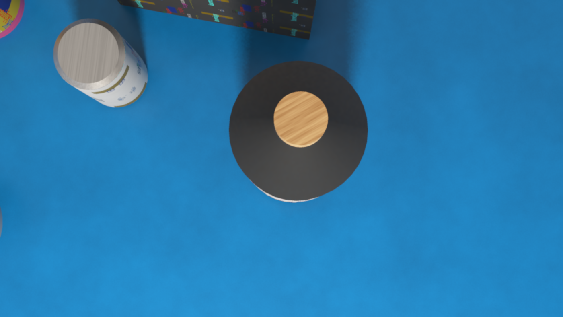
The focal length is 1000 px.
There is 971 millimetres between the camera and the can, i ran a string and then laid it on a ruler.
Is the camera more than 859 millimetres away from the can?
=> Yes
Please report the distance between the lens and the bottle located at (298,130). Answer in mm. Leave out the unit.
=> 732
